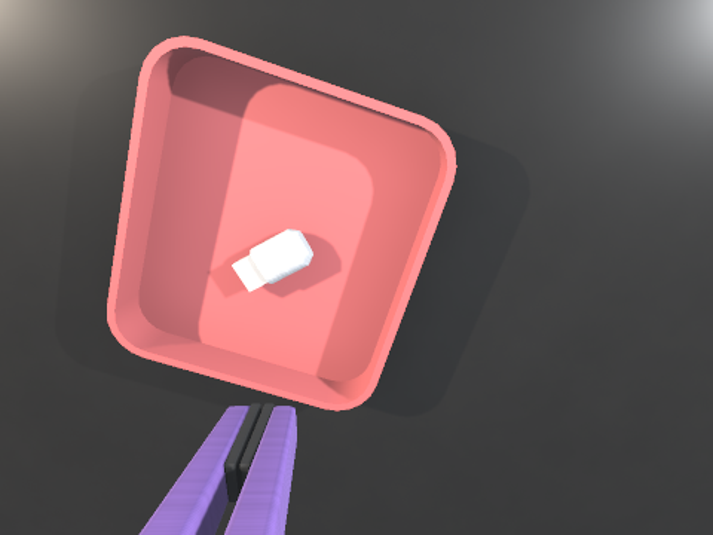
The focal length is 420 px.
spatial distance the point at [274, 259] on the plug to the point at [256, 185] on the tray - 2 inches
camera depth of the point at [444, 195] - 10 inches
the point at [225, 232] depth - 12 inches
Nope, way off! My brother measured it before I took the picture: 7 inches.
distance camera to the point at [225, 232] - 7 inches
